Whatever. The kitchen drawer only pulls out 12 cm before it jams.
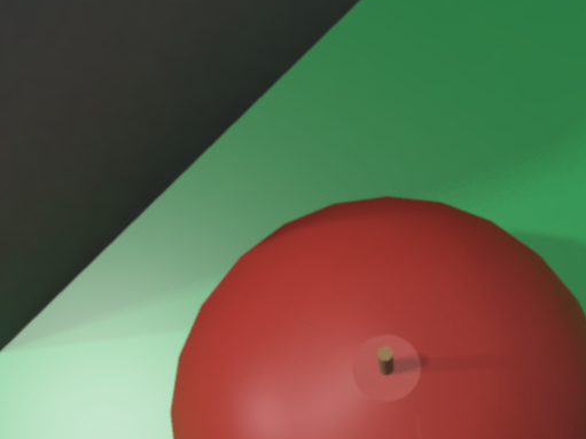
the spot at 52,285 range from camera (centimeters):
45
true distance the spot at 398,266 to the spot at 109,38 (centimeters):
6
